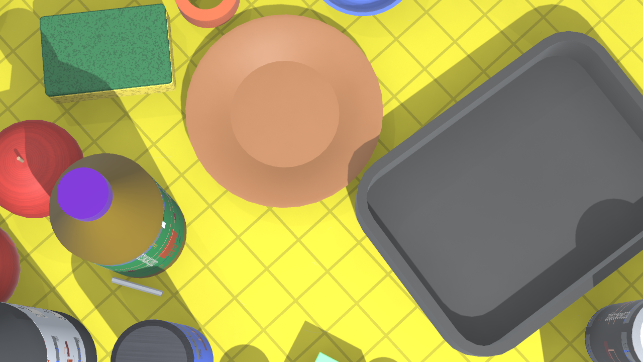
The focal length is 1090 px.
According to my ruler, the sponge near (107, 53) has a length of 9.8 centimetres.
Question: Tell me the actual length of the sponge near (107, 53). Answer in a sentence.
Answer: The longest visible dimension of the sponge near (107, 53) is 9.8 centimetres.

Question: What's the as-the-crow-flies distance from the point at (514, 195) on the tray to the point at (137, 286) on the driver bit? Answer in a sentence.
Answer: The vector from the point at (514, 195) on the tray to the point at (137, 286) on the driver bit has a length of 29.5 centimetres.

